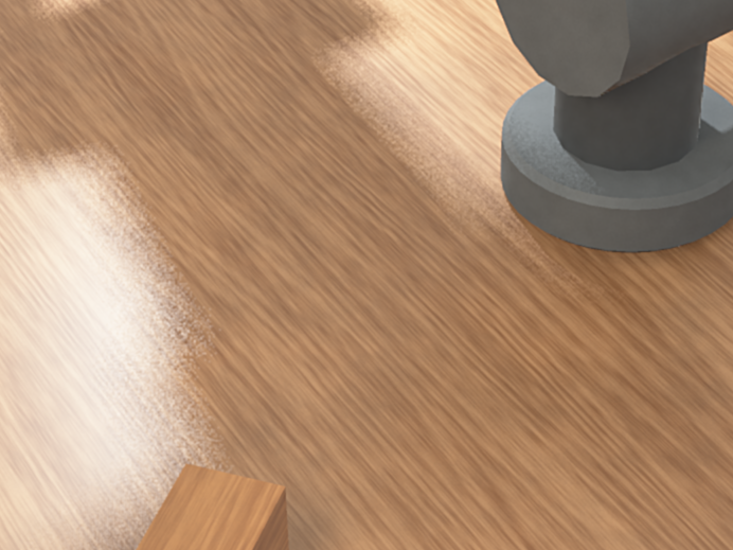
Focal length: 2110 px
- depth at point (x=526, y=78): 1217 millimeters.
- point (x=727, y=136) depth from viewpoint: 1109 millimeters.
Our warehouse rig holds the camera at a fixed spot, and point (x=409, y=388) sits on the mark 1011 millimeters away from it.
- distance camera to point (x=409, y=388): 1011 millimeters.
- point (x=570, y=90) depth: 1049 millimeters.
